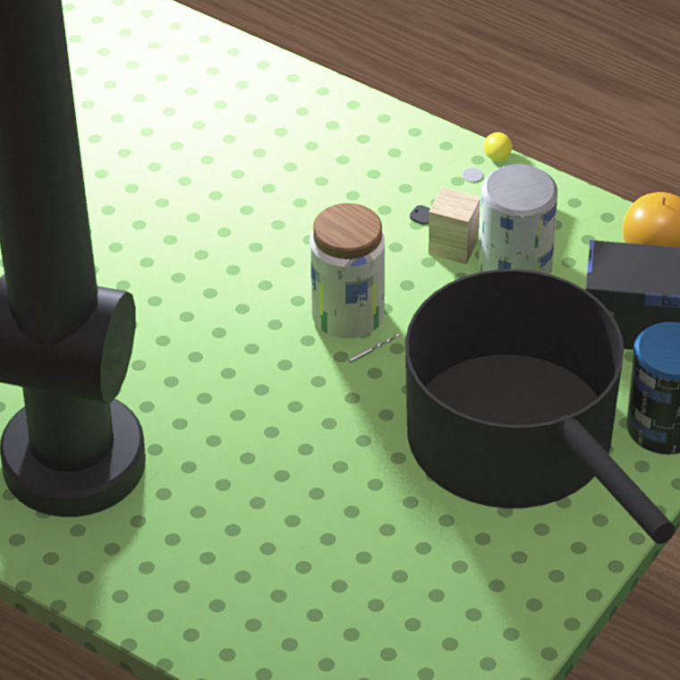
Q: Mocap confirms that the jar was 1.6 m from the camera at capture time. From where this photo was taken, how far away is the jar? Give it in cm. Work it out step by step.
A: Depth ≈ 160.0 cm, as given
No estimate is needed, so the answer is 160.0 cm.
